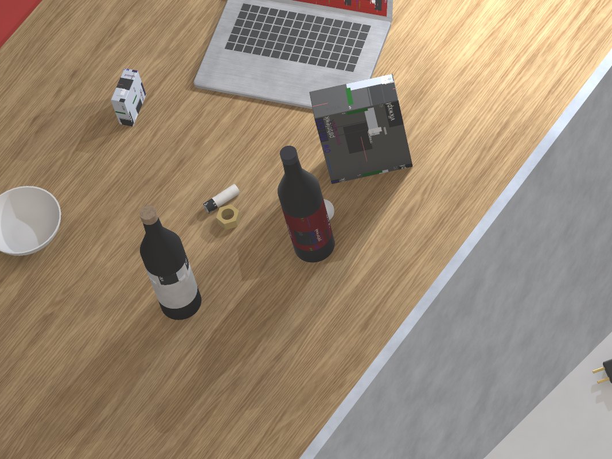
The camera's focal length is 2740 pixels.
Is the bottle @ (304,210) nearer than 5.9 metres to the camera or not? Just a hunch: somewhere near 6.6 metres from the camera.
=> yes
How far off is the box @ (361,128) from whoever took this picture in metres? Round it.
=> 5 metres
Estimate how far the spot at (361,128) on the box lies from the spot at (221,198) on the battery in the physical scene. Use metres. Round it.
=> 0.3 metres
